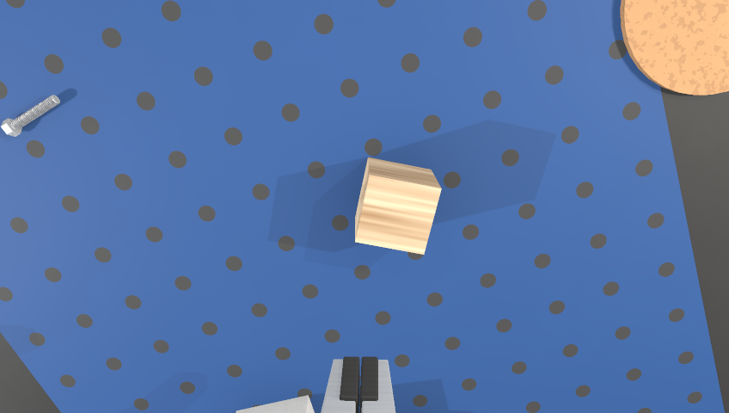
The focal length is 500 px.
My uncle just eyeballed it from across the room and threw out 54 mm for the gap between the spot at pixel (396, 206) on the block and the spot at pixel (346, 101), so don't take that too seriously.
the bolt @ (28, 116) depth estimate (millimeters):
246
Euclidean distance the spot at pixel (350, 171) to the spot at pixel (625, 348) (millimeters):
201
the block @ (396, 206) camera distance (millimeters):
235
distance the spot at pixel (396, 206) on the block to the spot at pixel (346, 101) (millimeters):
61
